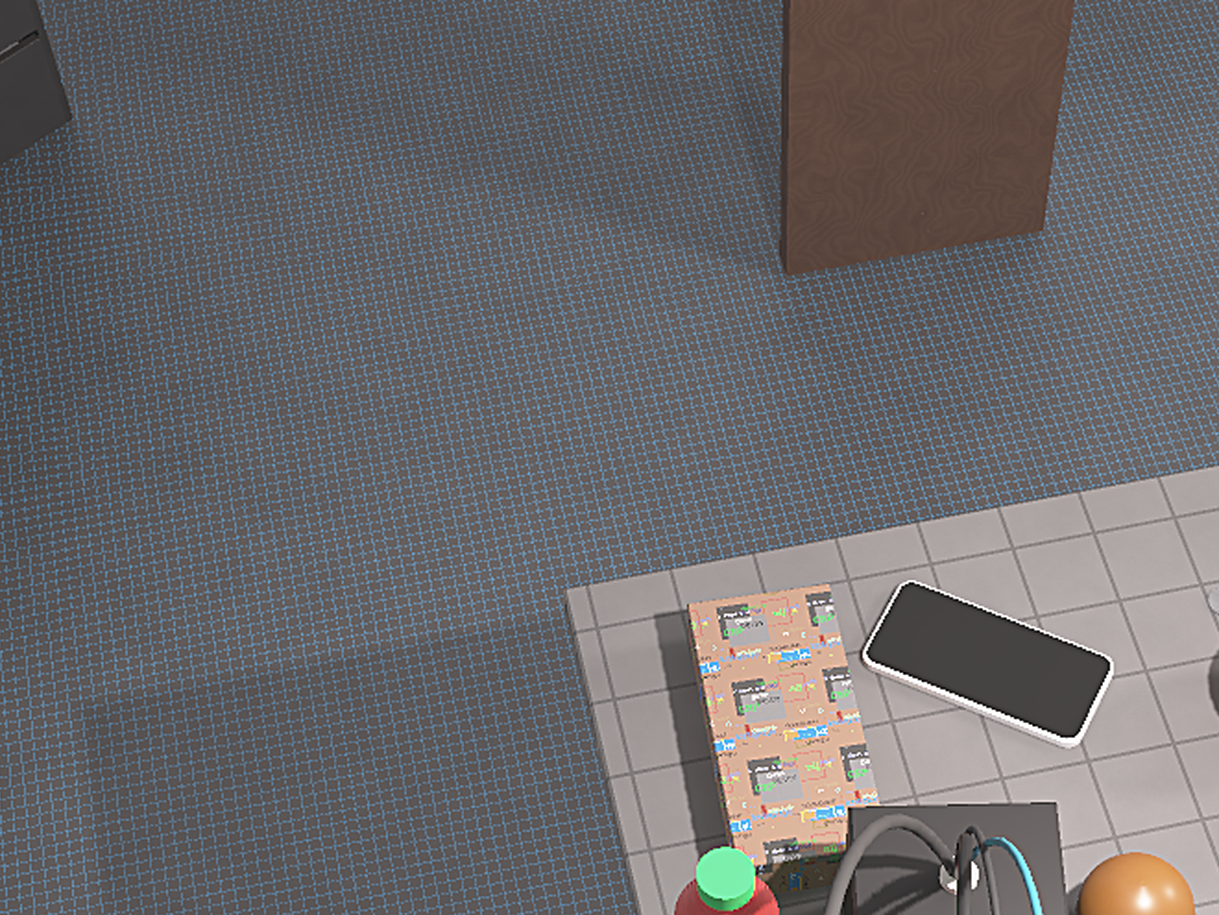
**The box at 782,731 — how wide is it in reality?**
Around 0.09 m across.

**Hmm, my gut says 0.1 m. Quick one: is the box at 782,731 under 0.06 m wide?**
No.

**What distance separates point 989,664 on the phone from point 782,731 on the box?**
0.15 m or so.

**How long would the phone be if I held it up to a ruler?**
It's 0.14 m long.

